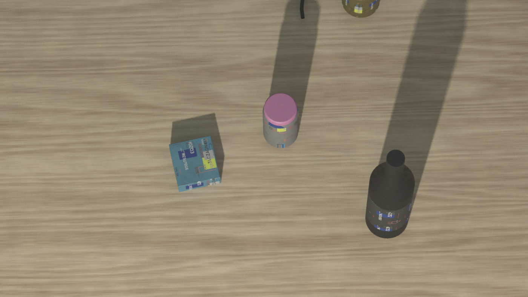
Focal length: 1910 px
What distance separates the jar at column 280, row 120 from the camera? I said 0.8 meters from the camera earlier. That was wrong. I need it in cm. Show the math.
Real span ≈ 6.1 cm
Opposite edges: (263, 120), (298, 120)
Span in pixels = 298 - 263 = 35 px
Depth = focal length * real span / span in pixels = 1910 * 6.1 / 35 = 332.9 cm
